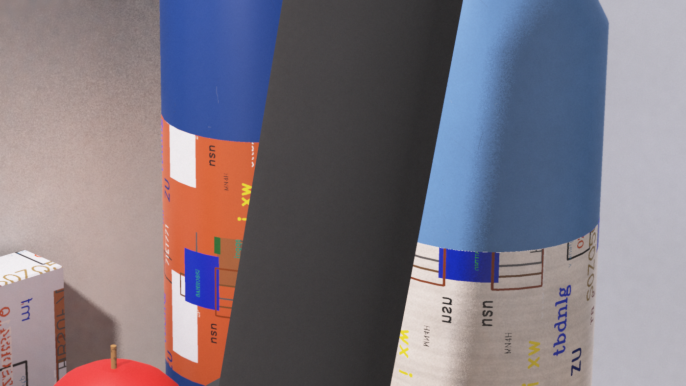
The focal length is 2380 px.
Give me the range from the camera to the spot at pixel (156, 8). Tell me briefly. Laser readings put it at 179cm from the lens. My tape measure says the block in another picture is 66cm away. From what you told me, 179cm.
